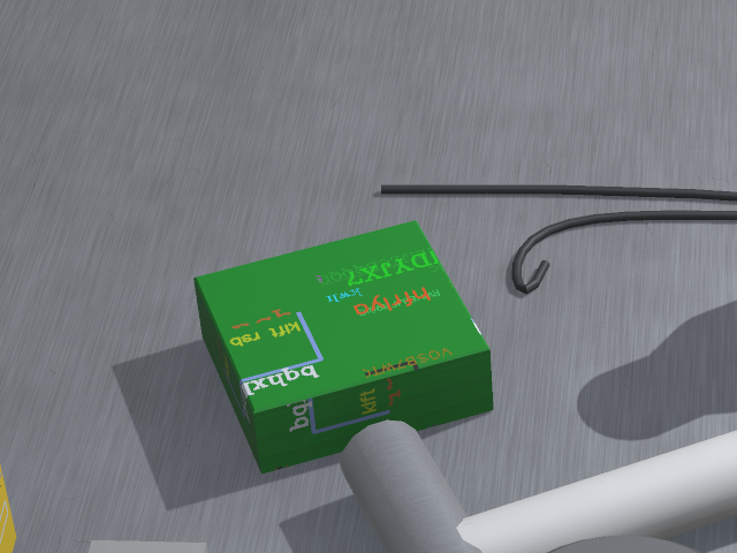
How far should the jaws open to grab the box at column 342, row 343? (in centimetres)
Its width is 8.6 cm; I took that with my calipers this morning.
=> 8.6
